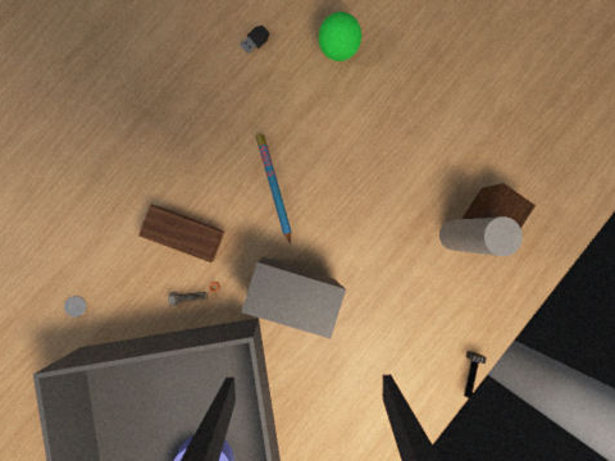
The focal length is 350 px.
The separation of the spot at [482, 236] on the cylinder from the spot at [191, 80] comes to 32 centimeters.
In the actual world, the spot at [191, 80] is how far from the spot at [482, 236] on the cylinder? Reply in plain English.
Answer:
Between the spot at [482, 236] on the cylinder and the spot at [191, 80], the distance is 32 centimeters.
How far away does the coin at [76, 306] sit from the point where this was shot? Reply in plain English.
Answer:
Along the camera's viewing axis, the coin at [76, 306] is 34.9 centimeters out.
